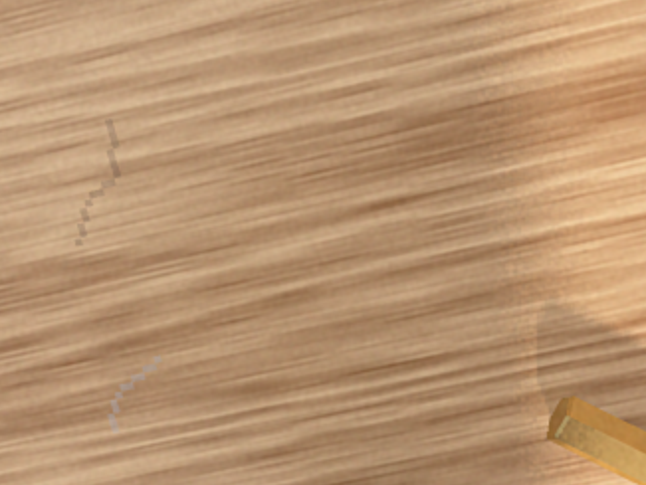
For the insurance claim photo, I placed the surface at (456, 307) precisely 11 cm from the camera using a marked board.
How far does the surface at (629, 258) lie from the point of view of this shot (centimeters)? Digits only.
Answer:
10.7
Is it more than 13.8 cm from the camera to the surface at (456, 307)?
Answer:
nope
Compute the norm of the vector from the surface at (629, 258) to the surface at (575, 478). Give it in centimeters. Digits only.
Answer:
2.4
